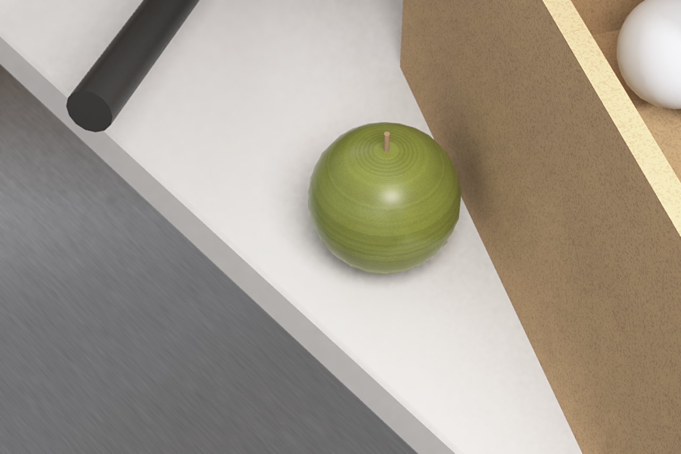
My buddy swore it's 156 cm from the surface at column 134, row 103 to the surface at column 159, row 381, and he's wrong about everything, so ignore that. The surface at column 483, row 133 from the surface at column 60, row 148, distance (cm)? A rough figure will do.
116

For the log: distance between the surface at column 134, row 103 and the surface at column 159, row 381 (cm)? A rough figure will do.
82

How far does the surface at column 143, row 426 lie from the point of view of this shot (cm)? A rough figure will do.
148

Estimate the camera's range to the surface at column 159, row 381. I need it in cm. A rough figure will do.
151

